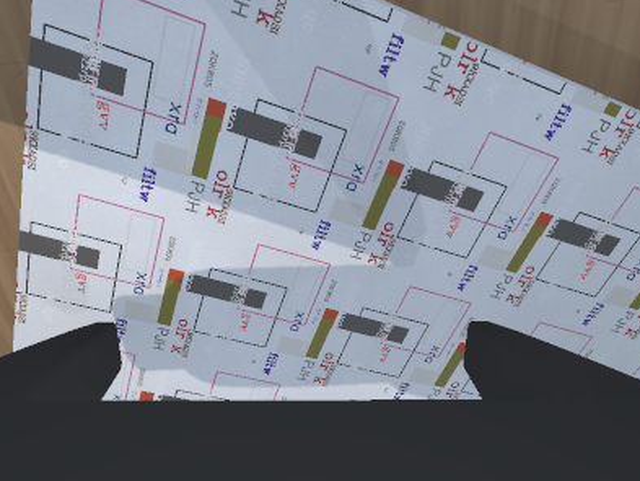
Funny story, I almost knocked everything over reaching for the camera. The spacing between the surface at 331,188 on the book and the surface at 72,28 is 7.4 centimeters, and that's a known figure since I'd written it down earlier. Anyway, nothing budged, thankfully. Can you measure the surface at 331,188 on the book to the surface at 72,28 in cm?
7.4 centimeters
